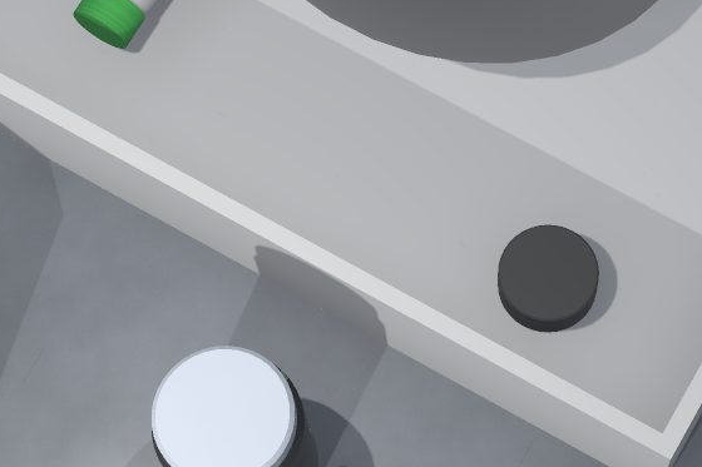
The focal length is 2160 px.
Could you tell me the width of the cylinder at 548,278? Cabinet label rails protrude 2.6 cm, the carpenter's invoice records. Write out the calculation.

Distance from the camera ~ 101.8 cm
Edges: (498, 279), (598, 279)
Size in pixels = 598 - 498 = 100 px
Physical size = distance from the camera * size in pixels / focal length = 101.8 * 100 / 2160 = 4.7 cm
